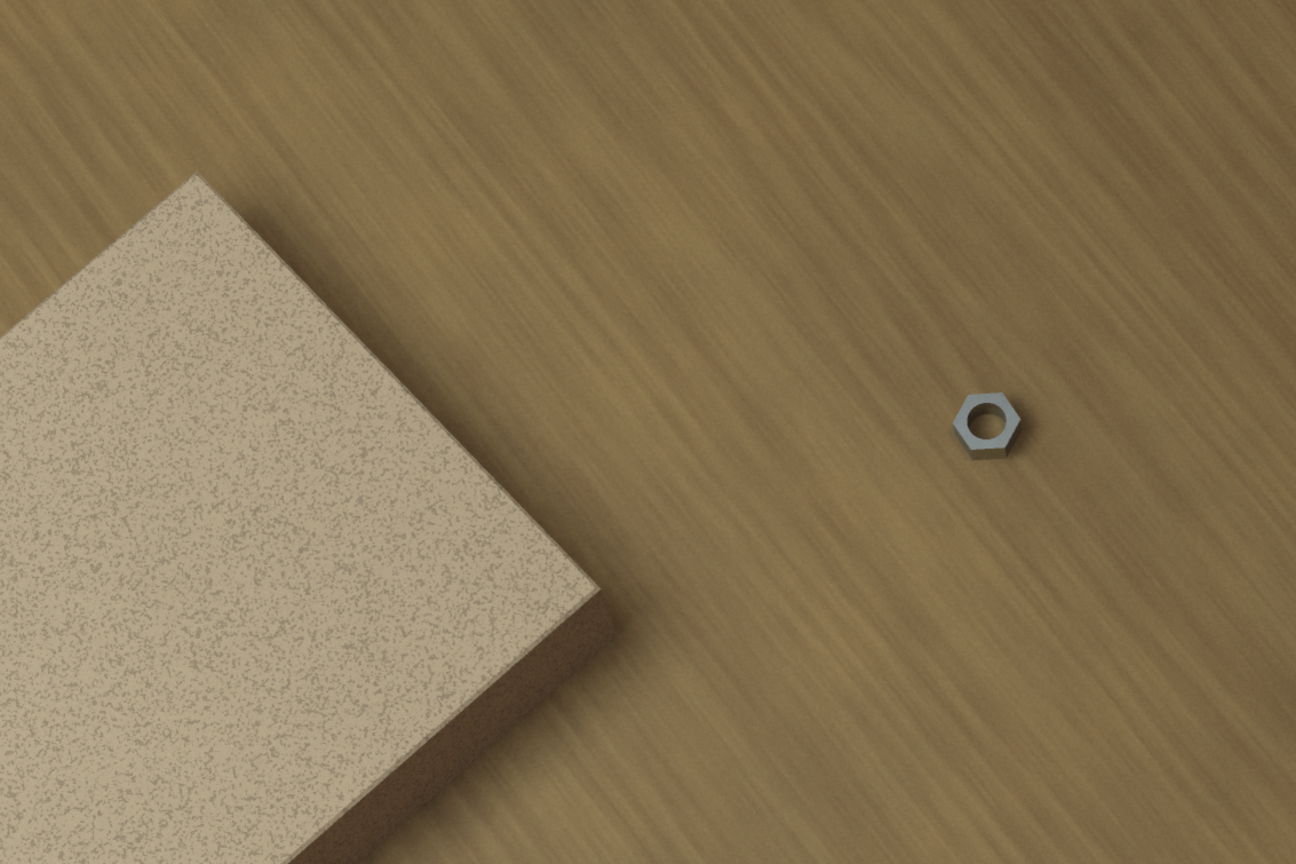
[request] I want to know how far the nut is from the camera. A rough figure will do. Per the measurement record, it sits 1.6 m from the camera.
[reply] 1.6 m
